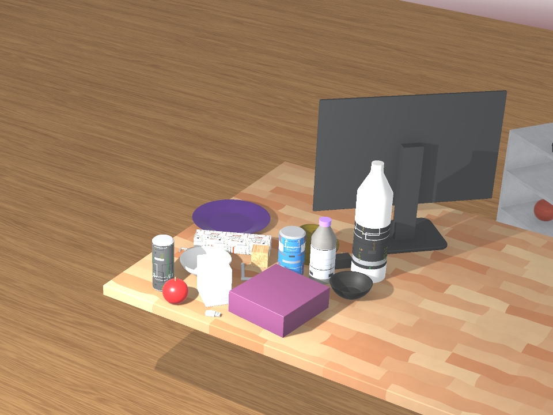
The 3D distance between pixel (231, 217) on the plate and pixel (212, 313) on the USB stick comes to 0.5 meters.
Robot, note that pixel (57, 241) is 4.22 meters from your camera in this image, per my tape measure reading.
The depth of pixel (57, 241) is 4.22 meters.
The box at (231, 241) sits 2.85 meters from the camera.
